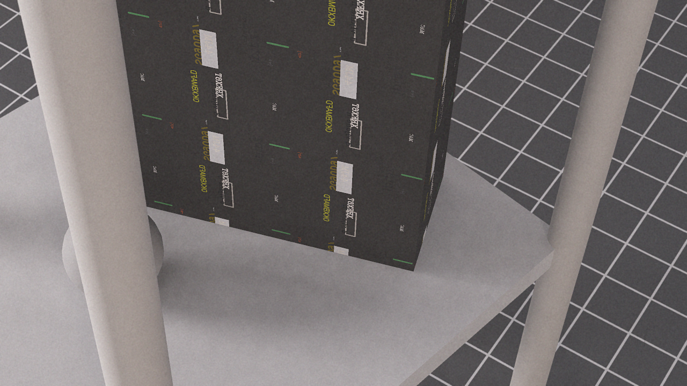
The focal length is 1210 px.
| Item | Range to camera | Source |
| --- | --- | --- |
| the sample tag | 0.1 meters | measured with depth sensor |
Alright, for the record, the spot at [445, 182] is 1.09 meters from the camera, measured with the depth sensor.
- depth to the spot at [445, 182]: 1.09 meters
